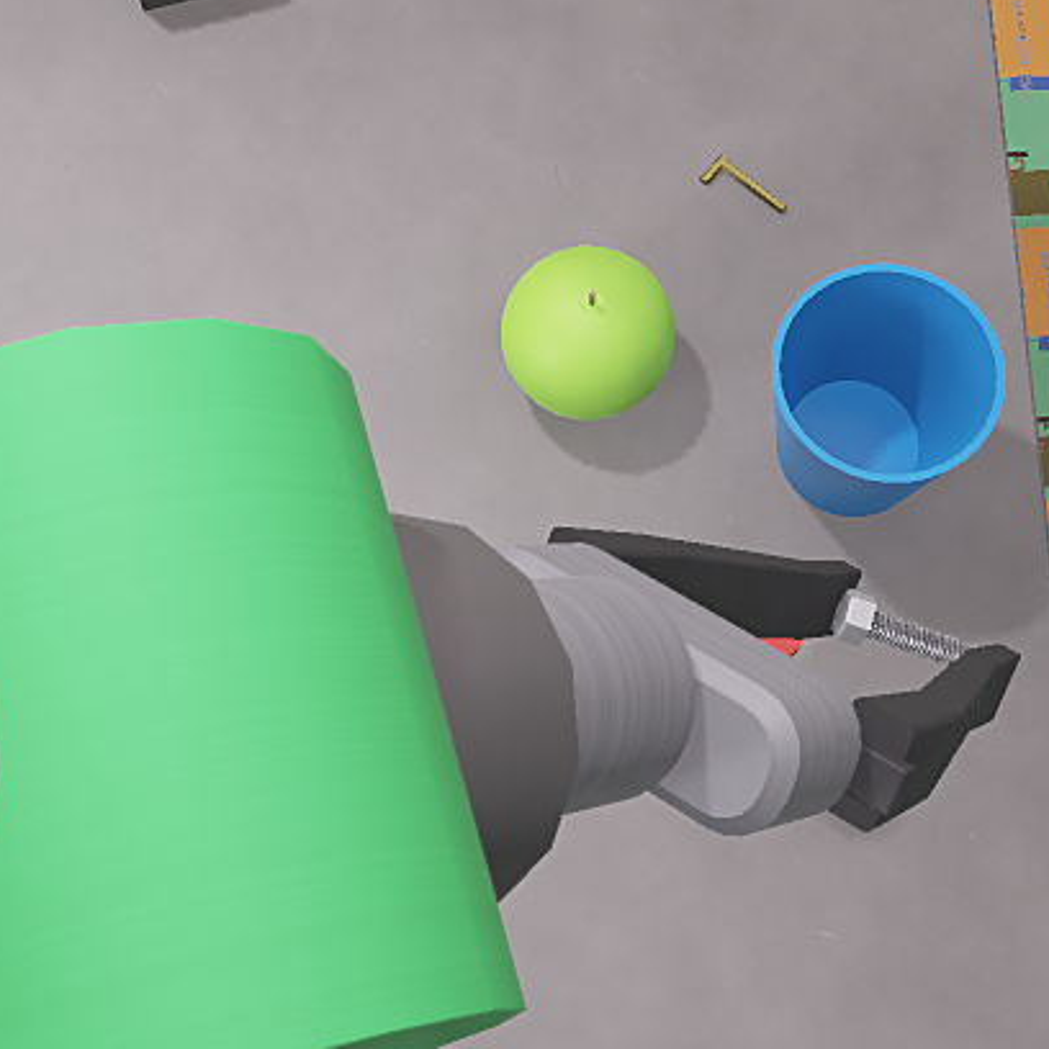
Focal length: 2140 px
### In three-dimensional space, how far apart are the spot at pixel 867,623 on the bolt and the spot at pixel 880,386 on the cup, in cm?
33.3 centimeters.

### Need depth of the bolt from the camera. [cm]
55.8 centimeters.

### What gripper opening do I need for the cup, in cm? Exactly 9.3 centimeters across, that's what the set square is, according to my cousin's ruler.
9.1 centimeters.

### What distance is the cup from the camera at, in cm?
87.8 centimeters.

